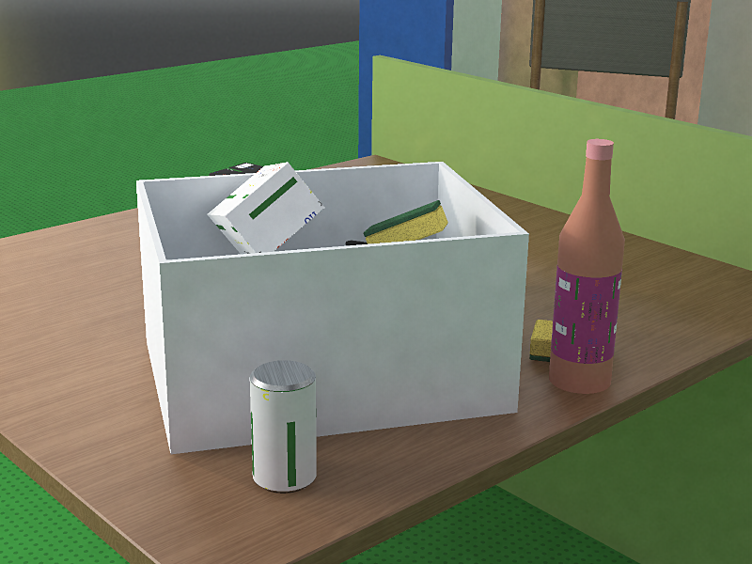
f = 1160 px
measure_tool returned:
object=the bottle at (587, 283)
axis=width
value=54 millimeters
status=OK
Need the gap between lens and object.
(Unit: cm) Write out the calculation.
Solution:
Physical span = 5.4 cm (given)
Edges: (557, 263), (621, 269)
Span in the image = sqrt((621 - 557)^2 + (269 - 263)^2) = 64 px
Distance from the camera = focal length * physical span / span in the image = 1160 * 5.4 / 64 = 97.9 cm
